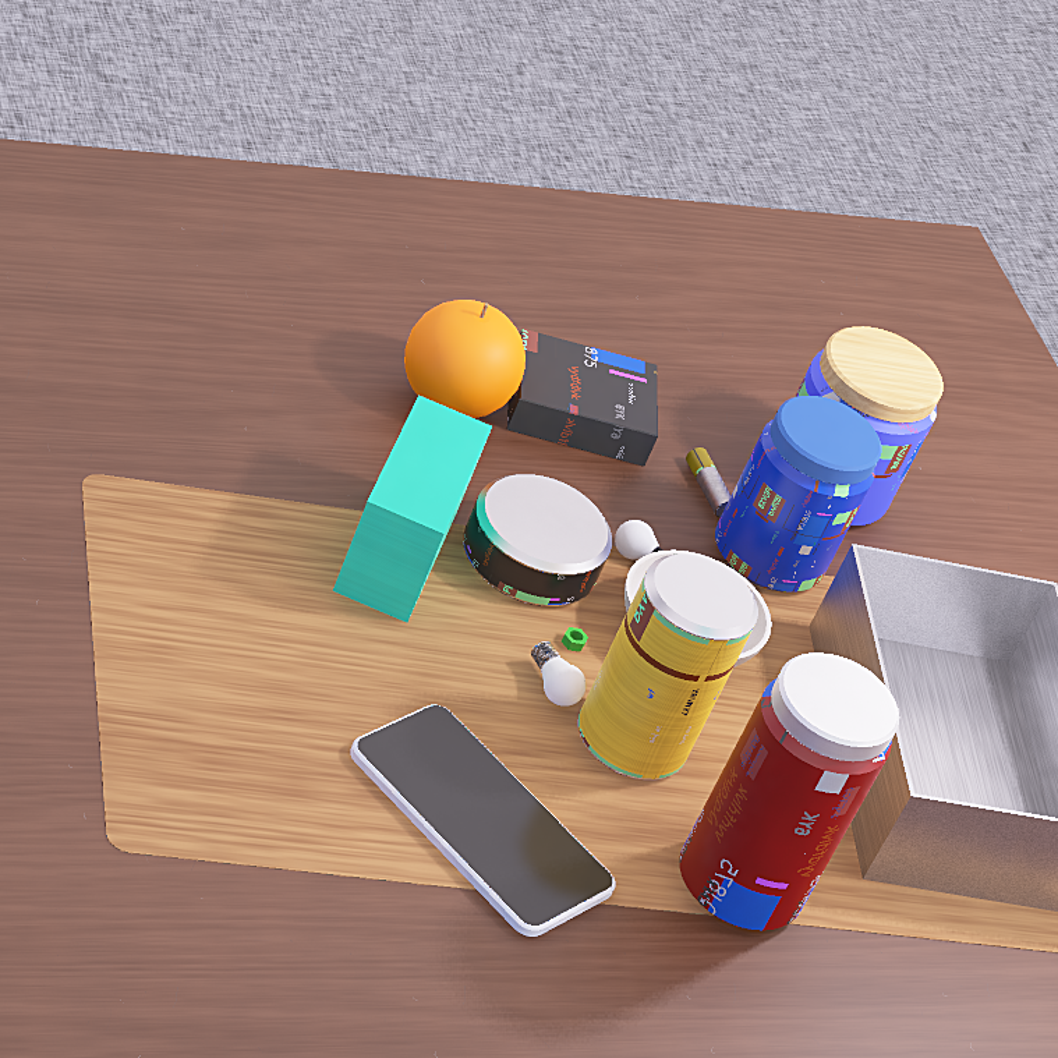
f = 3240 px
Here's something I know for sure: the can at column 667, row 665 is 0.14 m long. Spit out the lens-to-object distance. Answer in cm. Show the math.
Real size ≈ 14.0 cm (from the question)
Edges: (614, 769), (718, 562)
Size in the image = √((718 − 614)² + (769 − 562)²) = 232 px
Depth = focal length × real size ÷ size in the image = 3240 × 14.0 ÷ 232 = 195.5 cm
